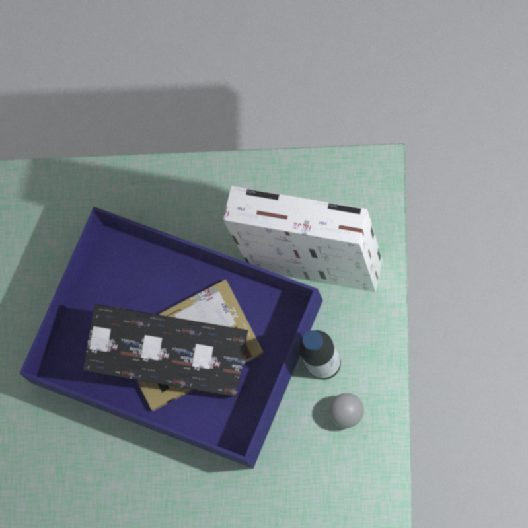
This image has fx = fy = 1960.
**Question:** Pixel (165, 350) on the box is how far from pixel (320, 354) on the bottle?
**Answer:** roughly 0.27 m

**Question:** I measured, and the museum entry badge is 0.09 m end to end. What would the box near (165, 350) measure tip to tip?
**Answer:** roughly 0.25 m

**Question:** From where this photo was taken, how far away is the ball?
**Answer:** roughly 3.13 m

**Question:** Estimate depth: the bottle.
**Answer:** roughly 3.07 m

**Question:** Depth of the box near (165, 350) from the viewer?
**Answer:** roughly 3.16 m

